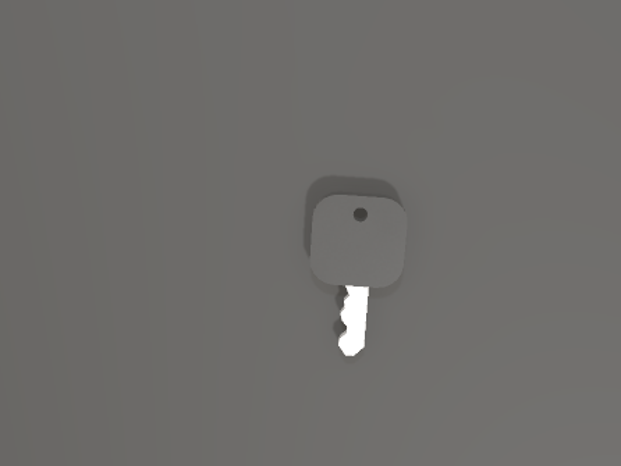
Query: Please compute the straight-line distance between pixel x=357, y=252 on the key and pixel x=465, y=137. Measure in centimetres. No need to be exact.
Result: 4 cm
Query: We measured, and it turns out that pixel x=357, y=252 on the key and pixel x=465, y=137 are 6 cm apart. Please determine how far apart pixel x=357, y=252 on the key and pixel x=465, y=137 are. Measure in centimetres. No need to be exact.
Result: 6 cm
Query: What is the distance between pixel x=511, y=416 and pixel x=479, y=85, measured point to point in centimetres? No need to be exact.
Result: 14 cm
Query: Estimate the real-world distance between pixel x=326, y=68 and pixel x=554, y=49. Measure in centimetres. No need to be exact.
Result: 8 cm
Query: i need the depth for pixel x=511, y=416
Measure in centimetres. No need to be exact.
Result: 35 cm
